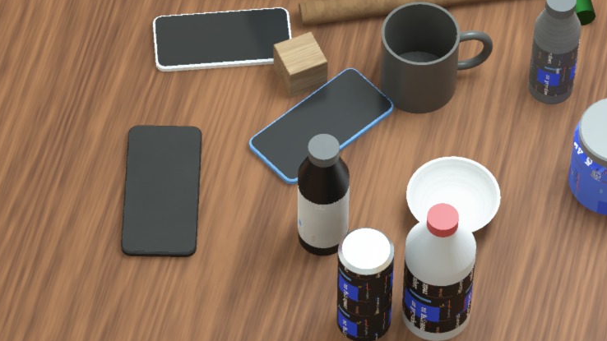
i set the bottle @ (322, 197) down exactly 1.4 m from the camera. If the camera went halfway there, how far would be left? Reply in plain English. That comes to 0.7 m.
